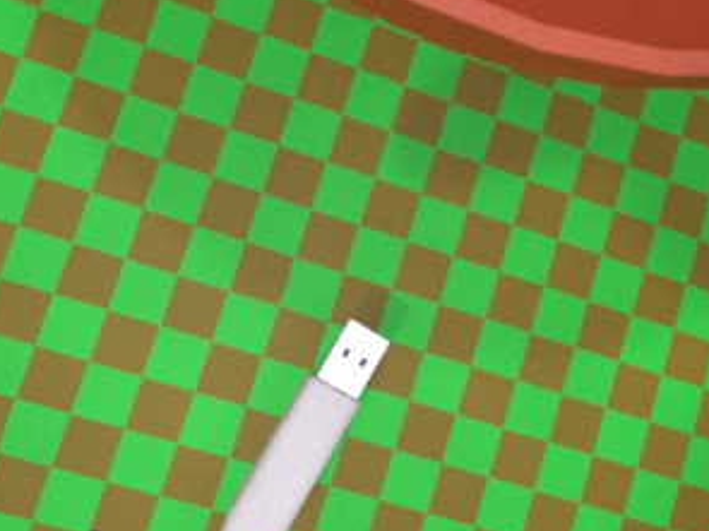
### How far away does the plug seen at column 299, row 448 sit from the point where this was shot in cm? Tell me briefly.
Close to 16.7 cm.

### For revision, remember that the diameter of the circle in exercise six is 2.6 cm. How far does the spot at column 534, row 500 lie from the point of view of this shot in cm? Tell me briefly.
Its depth is about 18.3 cm.

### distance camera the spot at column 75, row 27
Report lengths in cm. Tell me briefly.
Close to 17.7 cm.

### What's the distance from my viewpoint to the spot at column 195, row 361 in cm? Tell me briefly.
I'd say 17.7 cm.

